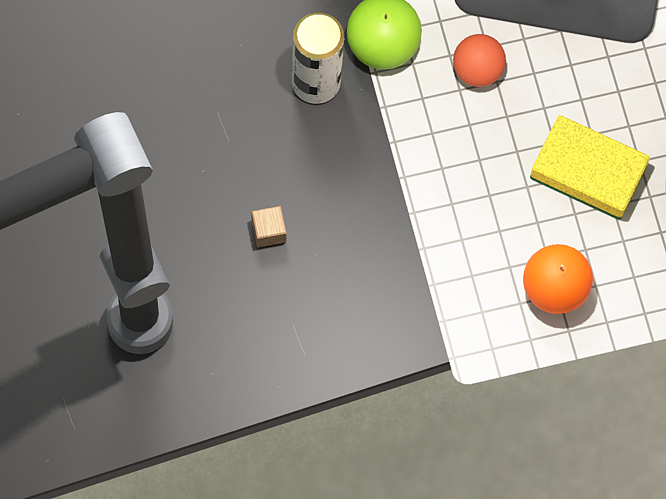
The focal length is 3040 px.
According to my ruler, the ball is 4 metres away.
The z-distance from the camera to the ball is 4 metres.
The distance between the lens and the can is 3.9 metres.
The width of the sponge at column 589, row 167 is 0.09 metres.
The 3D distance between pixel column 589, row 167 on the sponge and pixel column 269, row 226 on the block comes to 0.43 metres.
